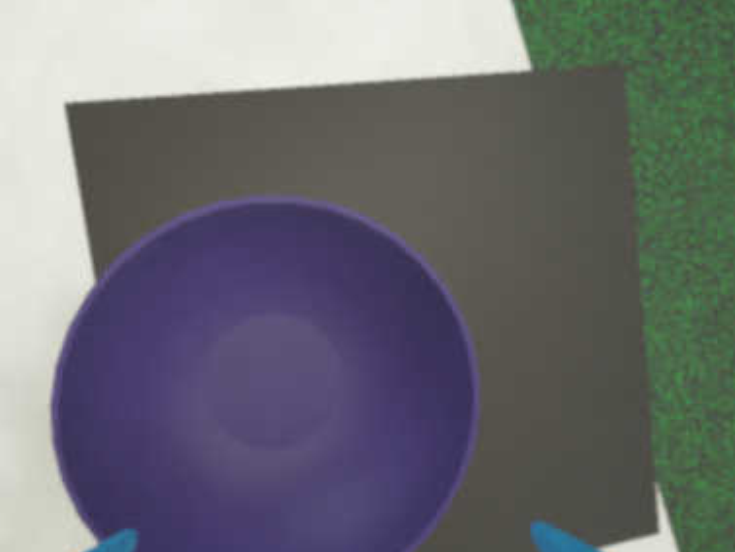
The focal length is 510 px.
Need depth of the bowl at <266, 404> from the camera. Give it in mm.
283 millimetres
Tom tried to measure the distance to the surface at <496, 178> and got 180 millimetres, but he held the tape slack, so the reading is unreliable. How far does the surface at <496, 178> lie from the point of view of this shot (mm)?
320 millimetres
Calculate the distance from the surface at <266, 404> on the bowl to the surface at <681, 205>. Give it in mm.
1089 millimetres
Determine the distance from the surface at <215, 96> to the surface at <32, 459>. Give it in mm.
221 millimetres
